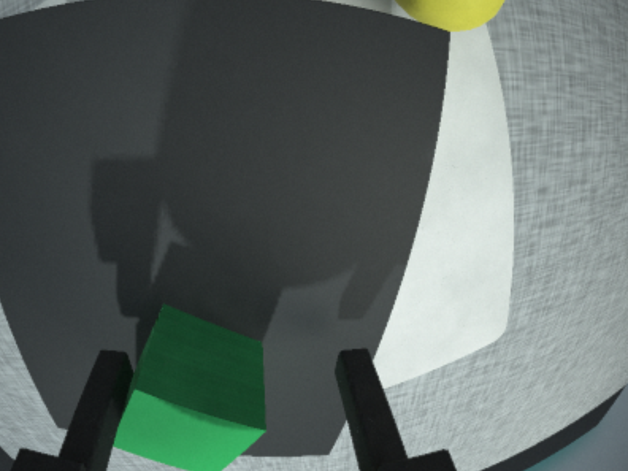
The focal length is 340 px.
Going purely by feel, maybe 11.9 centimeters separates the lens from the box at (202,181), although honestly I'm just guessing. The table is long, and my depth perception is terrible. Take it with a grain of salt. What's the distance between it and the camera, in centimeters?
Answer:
10.7
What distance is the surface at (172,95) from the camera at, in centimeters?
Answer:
9.4
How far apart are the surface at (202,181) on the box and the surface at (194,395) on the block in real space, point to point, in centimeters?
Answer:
7.1
